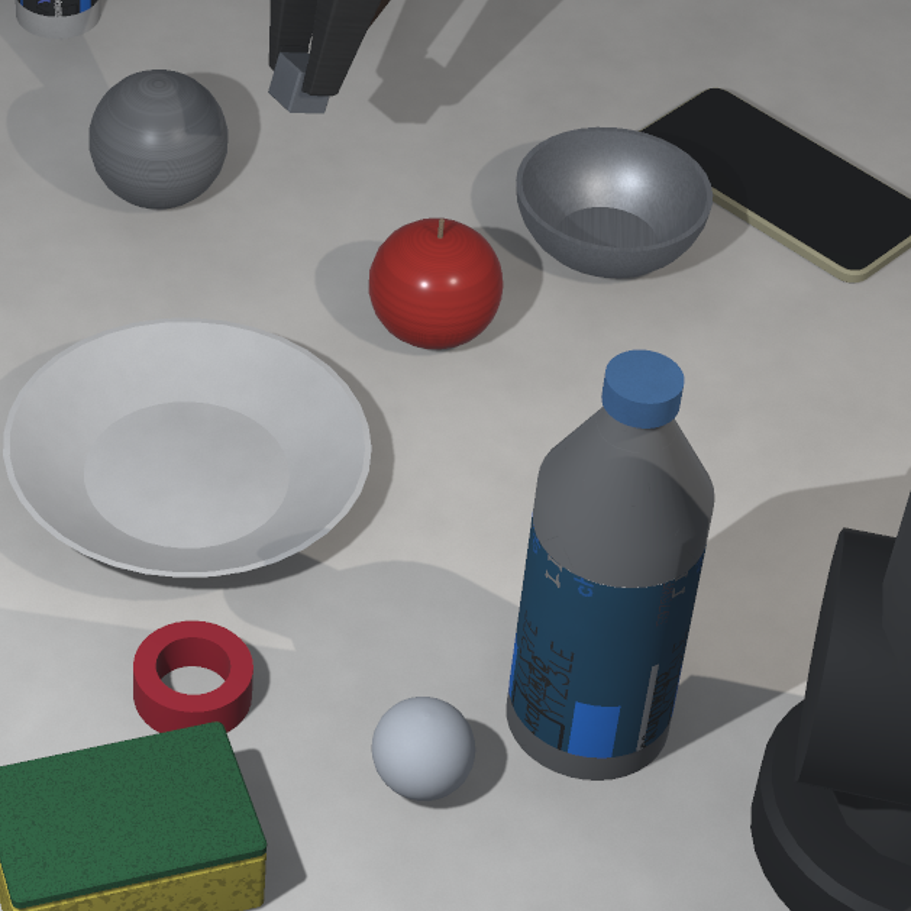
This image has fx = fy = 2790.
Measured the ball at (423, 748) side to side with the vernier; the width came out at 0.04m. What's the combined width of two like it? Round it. 0.08m.
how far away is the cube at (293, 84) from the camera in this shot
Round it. 1.27m.
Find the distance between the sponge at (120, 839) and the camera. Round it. 1.06m.
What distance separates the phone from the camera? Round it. 1.4m.
